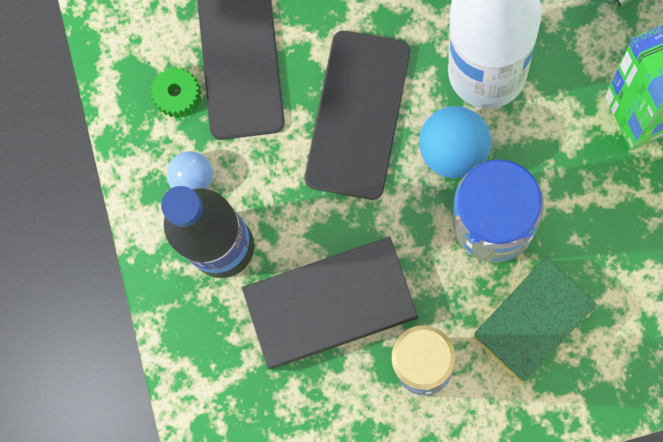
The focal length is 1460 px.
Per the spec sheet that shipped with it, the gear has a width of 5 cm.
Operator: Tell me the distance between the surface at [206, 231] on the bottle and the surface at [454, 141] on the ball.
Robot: It comes to 28 cm.
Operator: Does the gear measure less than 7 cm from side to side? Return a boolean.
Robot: true
